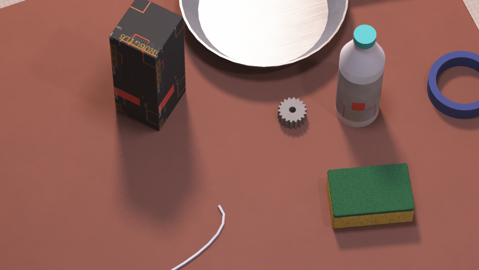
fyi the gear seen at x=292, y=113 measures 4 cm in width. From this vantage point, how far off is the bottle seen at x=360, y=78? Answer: 280 cm
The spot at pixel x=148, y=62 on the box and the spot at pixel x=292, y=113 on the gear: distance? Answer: 25 cm
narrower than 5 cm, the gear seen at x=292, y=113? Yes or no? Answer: yes
